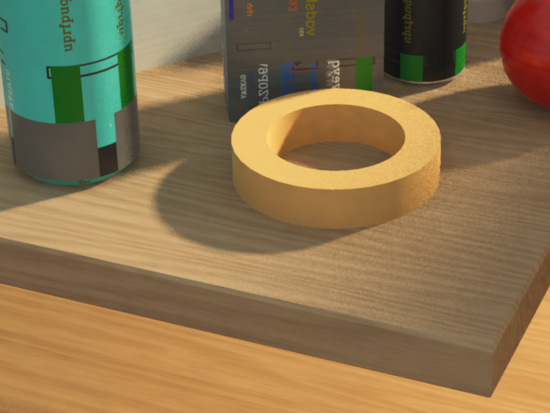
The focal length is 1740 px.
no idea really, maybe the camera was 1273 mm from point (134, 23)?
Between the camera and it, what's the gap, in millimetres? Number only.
1060
